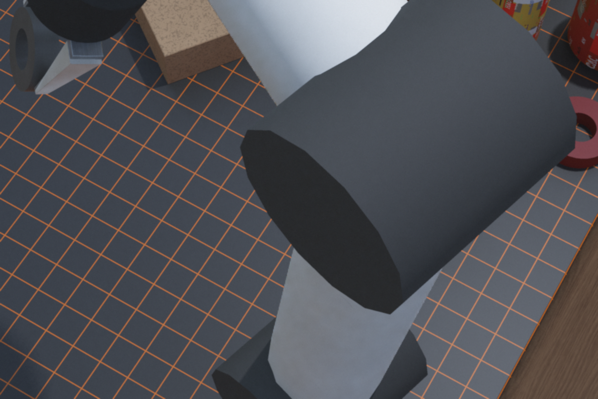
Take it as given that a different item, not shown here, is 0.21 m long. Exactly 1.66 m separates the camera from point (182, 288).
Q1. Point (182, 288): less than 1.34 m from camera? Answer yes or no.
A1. No

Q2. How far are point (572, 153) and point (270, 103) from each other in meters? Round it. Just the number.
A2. 0.39

